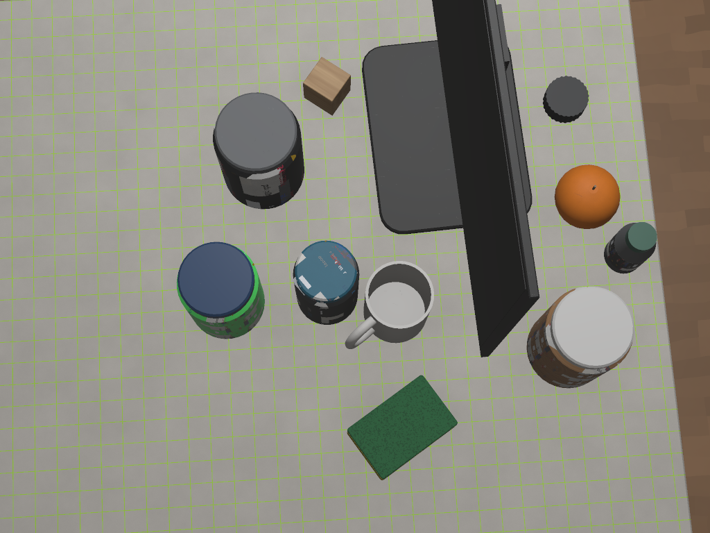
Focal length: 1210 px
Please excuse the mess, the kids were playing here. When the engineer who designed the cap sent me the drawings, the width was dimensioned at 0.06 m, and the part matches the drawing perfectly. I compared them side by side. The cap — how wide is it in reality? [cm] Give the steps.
True size: about 6.0 cm (your figure)
So the width is 6.0 cm.
